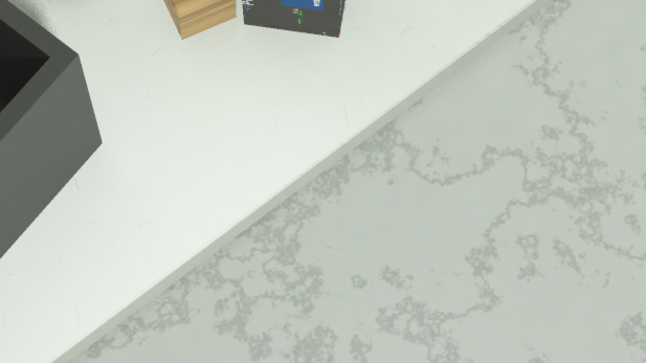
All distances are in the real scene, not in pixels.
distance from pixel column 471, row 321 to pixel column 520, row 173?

approximately 0.17 m

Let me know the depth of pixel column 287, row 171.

approximately 1.62 m

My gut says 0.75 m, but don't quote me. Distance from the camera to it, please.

approximately 1.62 m

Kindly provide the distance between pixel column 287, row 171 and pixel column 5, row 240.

approximately 0.21 m

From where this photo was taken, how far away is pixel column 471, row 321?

approximately 2.28 m

